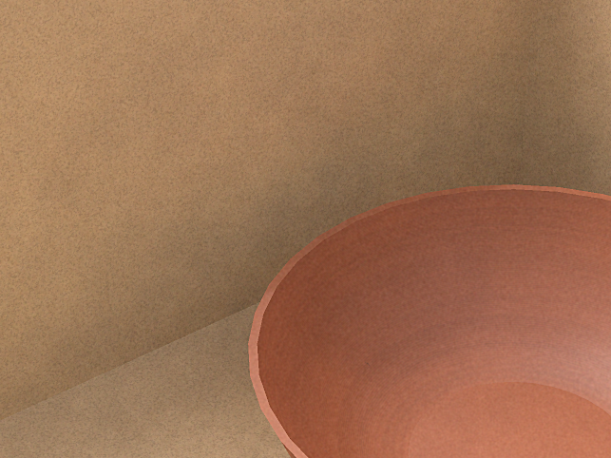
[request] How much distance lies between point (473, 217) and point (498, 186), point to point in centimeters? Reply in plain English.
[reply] 1.4 centimetres
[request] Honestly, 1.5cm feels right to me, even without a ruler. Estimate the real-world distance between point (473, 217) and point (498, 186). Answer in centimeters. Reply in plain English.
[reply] That's roughly 1.4 centimetres.
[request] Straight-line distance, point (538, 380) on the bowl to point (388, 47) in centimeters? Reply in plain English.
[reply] roughly 13.5 centimetres
